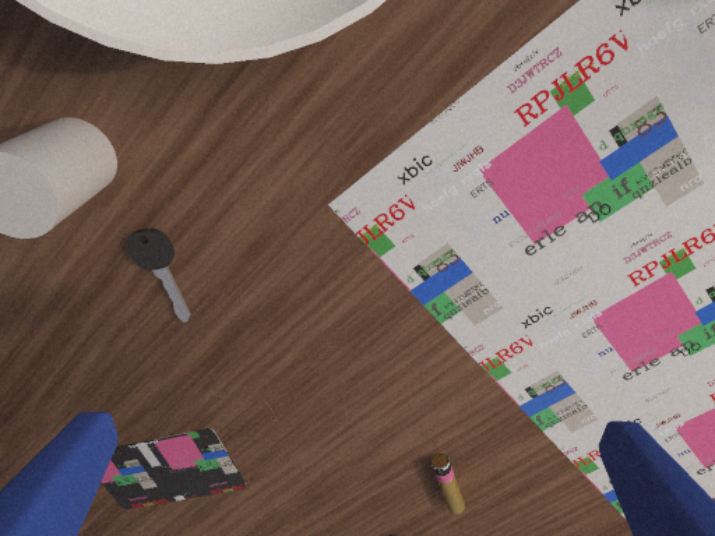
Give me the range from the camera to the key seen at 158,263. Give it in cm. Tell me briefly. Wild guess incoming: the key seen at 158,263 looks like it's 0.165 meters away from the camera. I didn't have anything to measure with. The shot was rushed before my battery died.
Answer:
The camera is separated from the key seen at 158,263 by 22.5 cm.
